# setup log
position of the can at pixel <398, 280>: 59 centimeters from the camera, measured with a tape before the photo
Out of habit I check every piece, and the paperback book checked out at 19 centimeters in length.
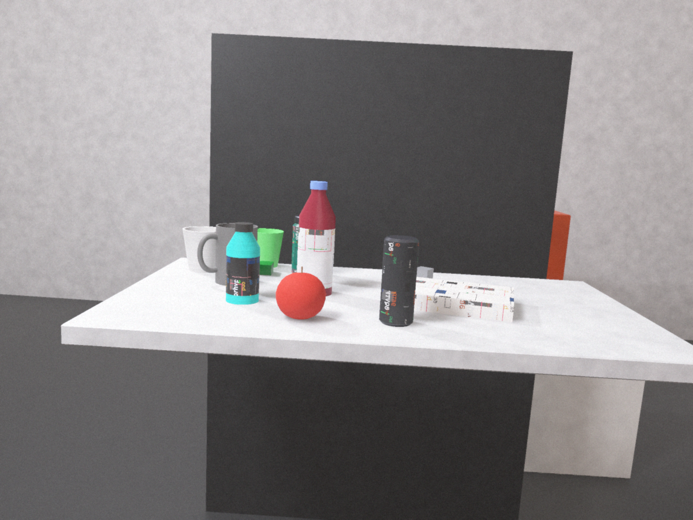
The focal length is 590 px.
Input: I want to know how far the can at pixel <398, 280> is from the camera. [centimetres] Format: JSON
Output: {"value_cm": 59}
